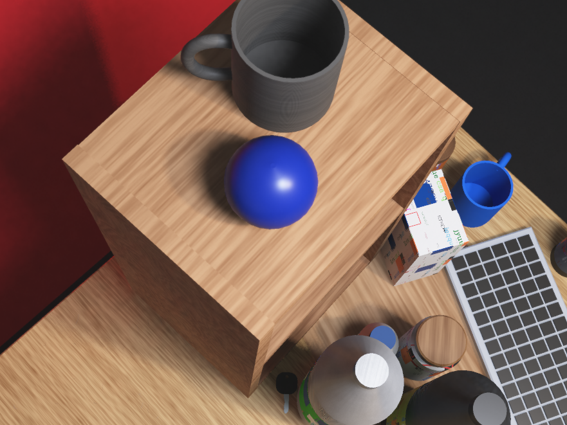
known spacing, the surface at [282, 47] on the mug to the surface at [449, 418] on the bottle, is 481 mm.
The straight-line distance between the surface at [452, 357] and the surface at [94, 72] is 868 mm.
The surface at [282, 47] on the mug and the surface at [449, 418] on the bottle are 481 mm apart.
